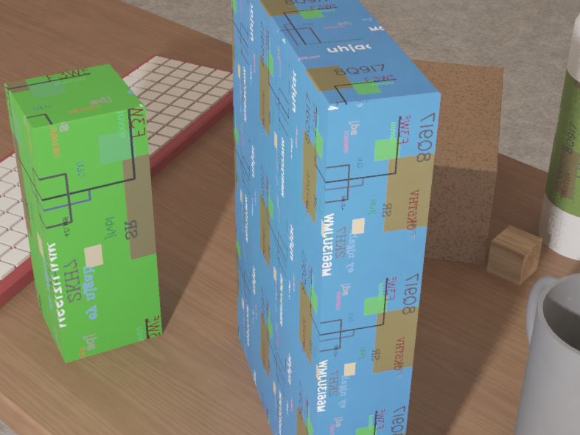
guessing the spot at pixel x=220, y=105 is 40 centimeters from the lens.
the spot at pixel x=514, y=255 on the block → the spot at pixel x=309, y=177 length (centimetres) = 35.4
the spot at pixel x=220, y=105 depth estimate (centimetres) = 101.6
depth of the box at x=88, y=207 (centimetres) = 65.6
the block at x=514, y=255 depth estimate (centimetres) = 78.6
